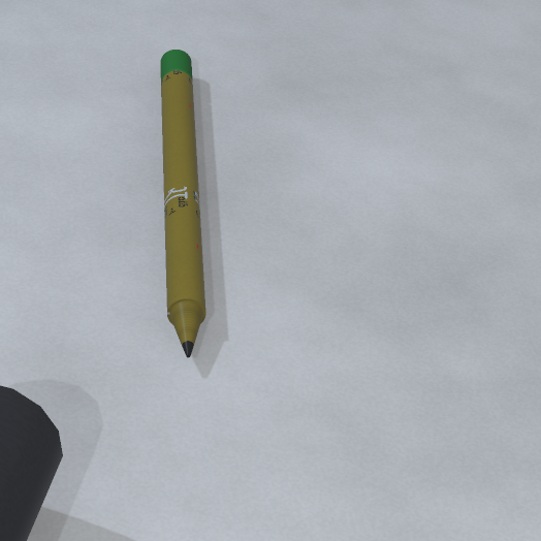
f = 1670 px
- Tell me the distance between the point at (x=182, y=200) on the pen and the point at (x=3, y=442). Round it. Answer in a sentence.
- From the point at (x=182, y=200) on the pen to the point at (x=3, y=442) it is 11 centimetres.
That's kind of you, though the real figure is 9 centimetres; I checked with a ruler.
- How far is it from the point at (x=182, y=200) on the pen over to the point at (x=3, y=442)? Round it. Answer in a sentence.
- A string stretched from the point at (x=182, y=200) on the pen to the point at (x=3, y=442) would measure 9 centimetres.
